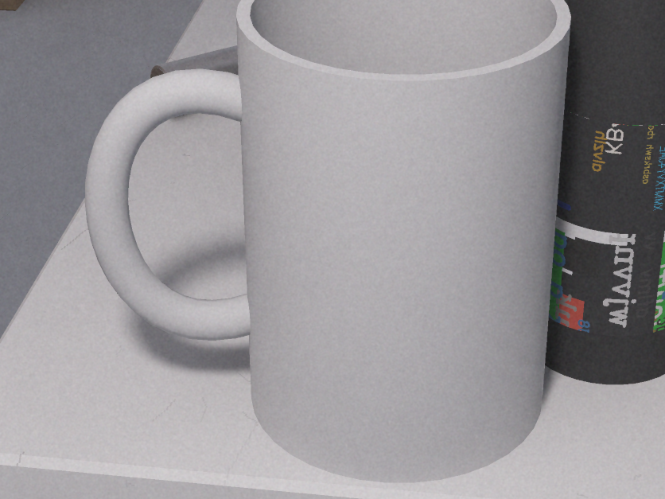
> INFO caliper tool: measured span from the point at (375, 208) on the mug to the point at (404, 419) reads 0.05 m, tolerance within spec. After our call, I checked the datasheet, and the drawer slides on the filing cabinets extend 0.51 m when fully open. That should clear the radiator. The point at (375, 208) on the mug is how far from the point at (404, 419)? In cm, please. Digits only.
5
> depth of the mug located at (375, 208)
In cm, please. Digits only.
30.6
